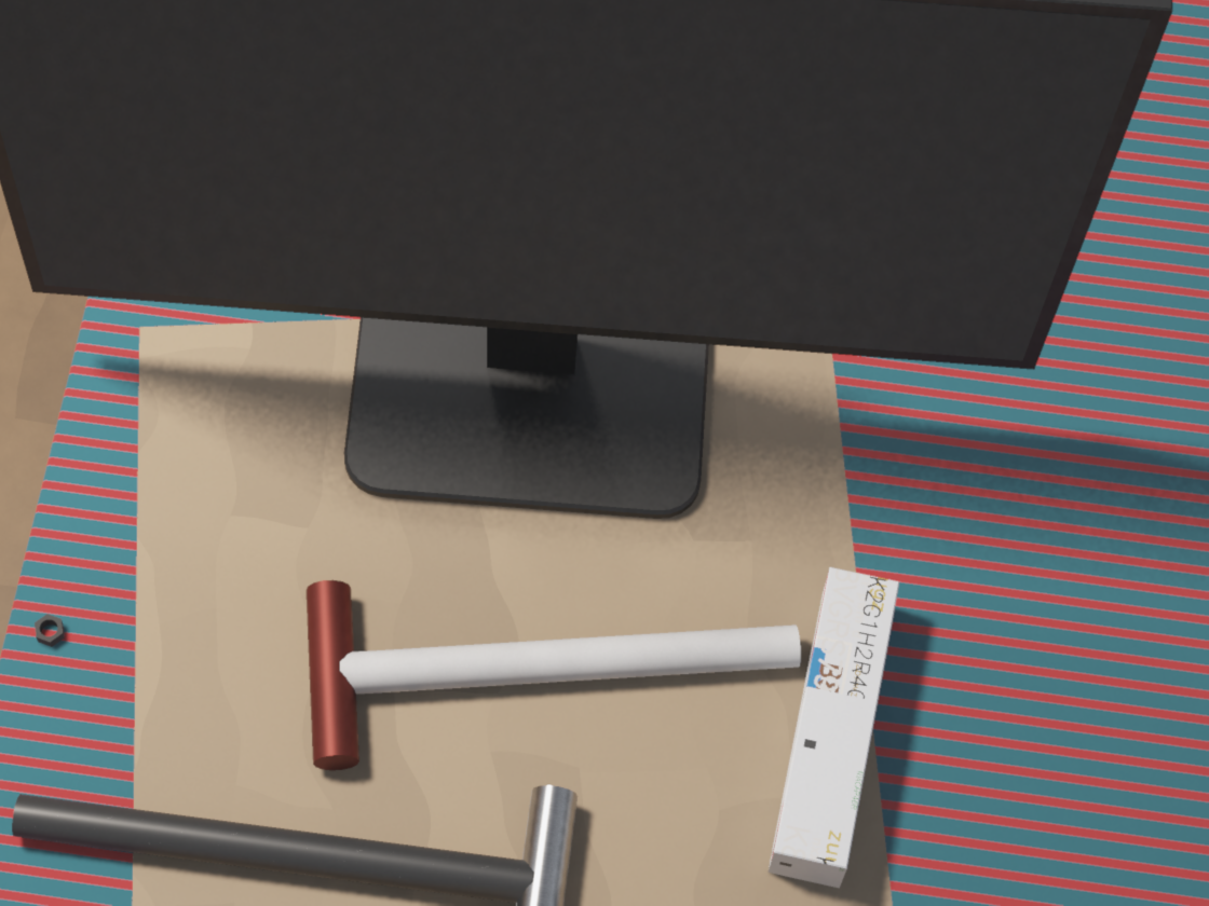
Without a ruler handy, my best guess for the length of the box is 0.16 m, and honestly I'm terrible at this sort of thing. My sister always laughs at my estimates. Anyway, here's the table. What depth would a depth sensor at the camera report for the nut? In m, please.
1.67
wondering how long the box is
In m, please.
0.18
